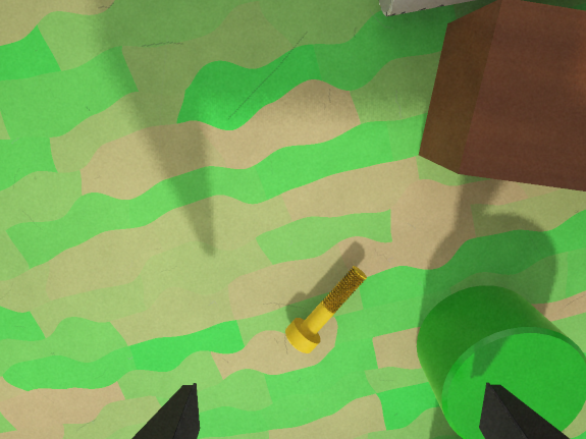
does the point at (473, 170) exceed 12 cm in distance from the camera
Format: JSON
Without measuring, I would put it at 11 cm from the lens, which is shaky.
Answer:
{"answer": false}
